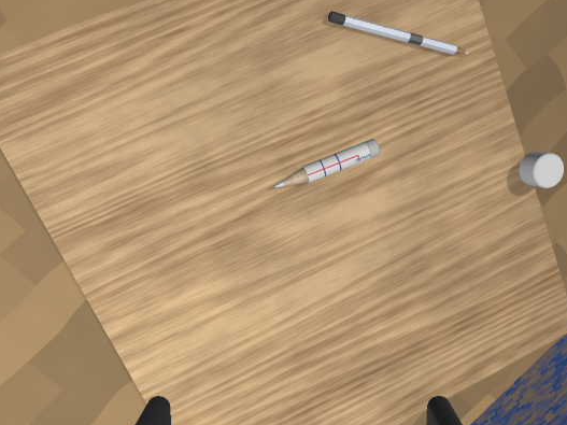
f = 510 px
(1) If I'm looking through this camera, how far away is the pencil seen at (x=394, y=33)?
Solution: 39.6 centimeters
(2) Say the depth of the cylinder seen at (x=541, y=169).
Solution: 42.5 centimeters
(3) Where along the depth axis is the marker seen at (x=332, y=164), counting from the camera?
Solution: 39.7 centimeters
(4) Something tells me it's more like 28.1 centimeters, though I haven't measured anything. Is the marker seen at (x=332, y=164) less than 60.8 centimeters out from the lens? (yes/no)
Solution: yes
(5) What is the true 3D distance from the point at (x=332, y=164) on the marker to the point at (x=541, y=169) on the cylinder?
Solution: 18.2 centimeters
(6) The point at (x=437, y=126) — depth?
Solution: 42.3 centimeters
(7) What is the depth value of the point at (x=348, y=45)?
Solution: 39.8 centimeters
